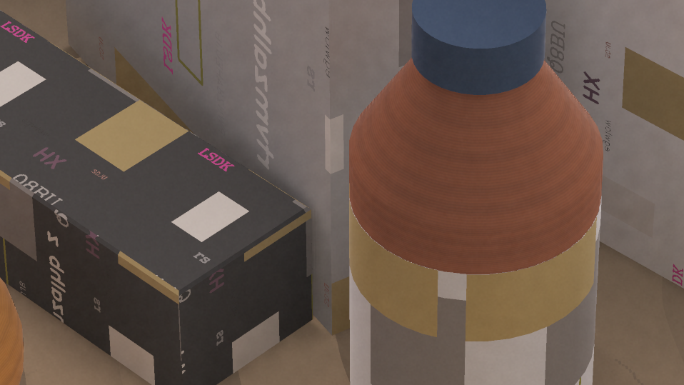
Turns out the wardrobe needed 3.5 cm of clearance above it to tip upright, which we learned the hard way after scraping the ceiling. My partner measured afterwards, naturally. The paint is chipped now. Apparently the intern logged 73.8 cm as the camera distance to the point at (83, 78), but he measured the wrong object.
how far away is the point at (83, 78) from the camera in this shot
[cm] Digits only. 97.3
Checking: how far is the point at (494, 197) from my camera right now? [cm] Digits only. 84.4
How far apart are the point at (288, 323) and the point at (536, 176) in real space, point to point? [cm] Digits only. 12.5
